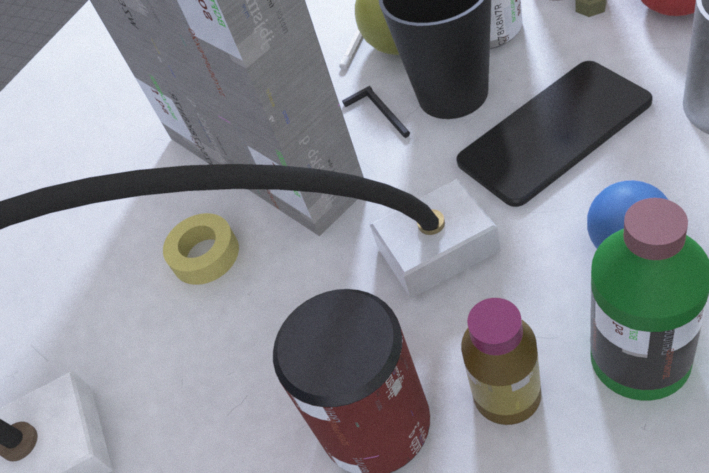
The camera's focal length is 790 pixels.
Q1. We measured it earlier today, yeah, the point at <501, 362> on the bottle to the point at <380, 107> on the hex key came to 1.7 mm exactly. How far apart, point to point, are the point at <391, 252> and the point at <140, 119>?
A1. About 338 mm, straight-line.

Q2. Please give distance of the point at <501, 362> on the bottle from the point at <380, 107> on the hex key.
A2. Roughly 315 mm. The 1.7 mm figure must have the wrong number or unit.

